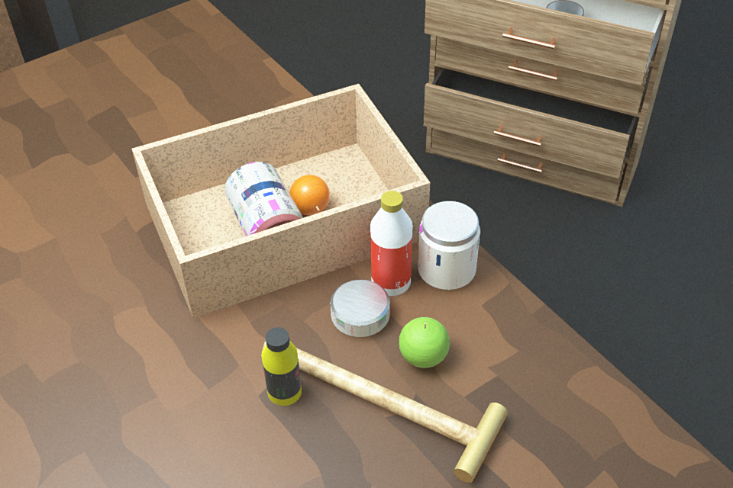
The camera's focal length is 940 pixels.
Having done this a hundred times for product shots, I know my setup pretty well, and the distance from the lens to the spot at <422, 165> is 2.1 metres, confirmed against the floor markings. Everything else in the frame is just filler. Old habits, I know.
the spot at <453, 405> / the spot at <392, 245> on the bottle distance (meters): 0.2
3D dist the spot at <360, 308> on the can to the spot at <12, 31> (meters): 1.4
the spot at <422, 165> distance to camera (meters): 2.1
